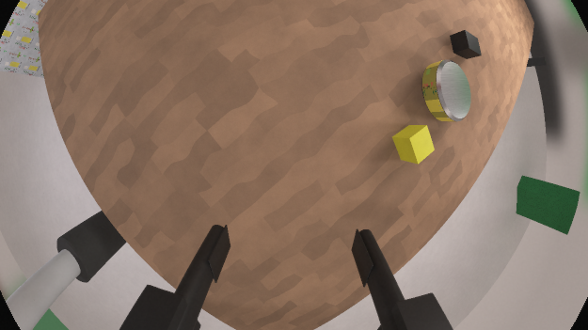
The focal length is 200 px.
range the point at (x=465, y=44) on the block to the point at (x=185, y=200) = 44.3 cm
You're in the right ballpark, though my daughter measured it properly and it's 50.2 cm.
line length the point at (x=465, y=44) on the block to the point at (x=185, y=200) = 50.2 cm
